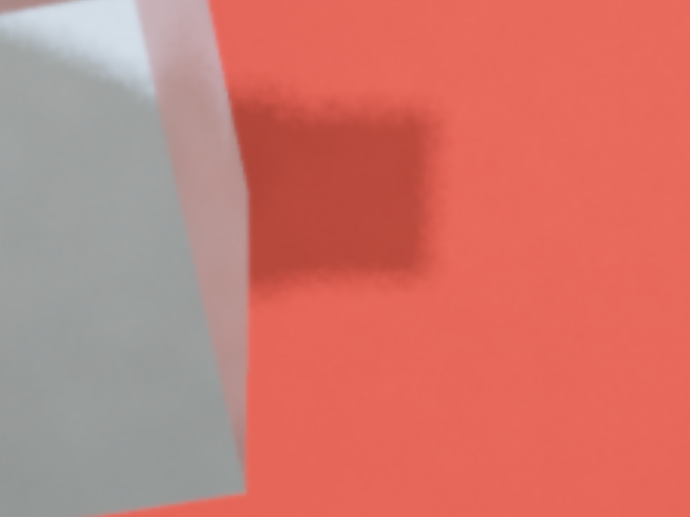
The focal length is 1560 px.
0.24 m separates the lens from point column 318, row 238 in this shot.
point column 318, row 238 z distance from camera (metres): 0.24
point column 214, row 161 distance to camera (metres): 0.192
